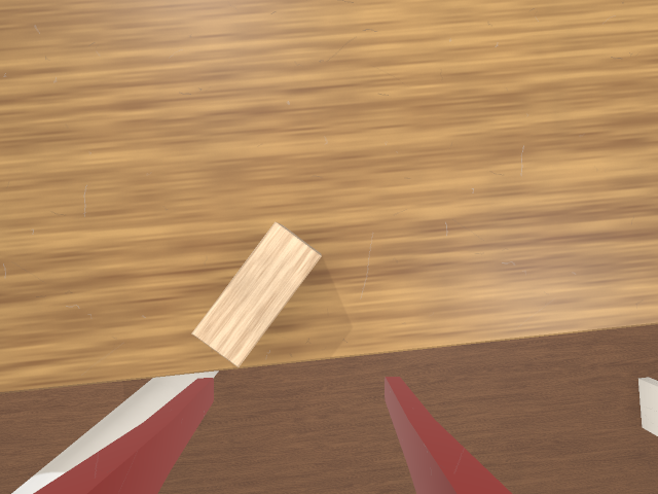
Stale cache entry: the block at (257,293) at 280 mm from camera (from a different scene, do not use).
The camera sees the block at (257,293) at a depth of 211 mm.
